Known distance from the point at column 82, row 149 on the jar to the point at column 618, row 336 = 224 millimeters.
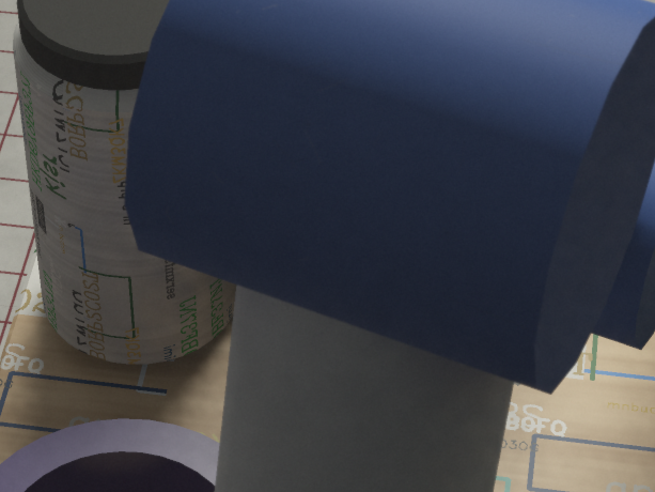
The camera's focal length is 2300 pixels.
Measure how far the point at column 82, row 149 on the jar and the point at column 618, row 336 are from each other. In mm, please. 224 millimeters.
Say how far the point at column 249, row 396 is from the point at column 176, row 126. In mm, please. About 61 millimeters.
